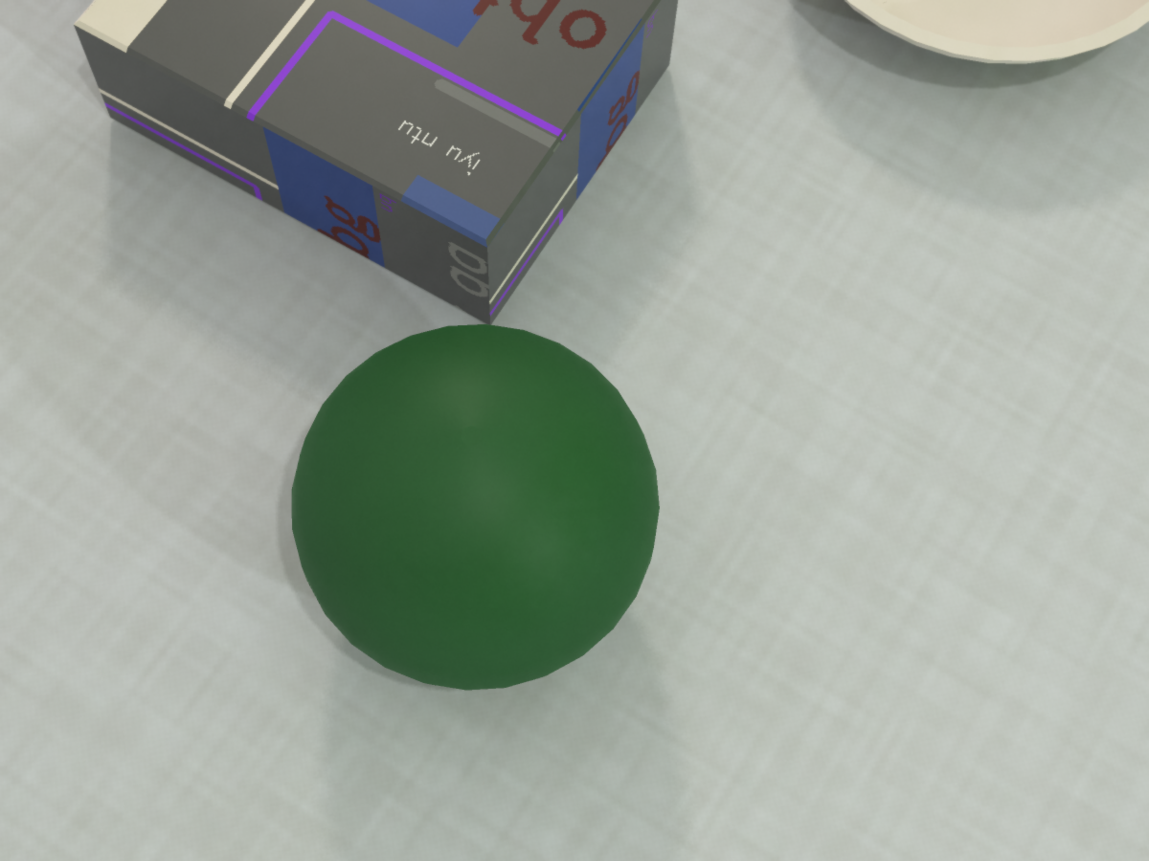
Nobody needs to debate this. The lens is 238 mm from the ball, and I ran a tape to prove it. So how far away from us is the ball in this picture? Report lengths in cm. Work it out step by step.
Depth ≈ 23.8 cm (as stated)
Answer: 23.8 cm
